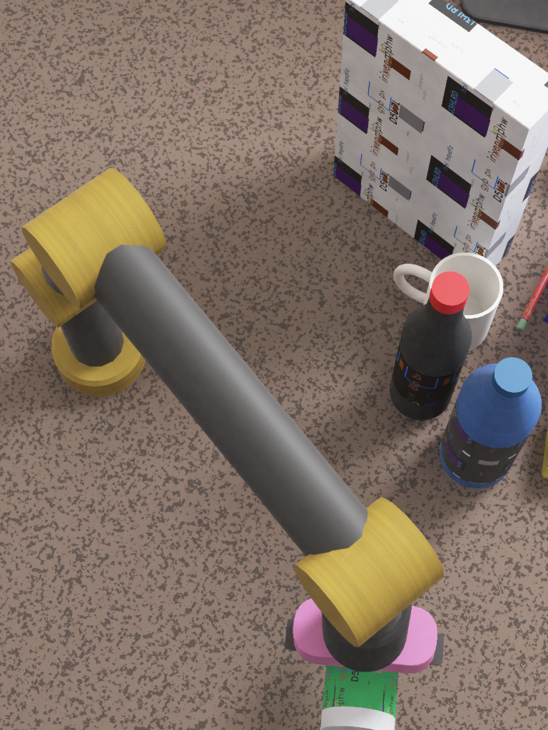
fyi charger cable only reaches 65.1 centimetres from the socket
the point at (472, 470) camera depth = 108.9 centimetres
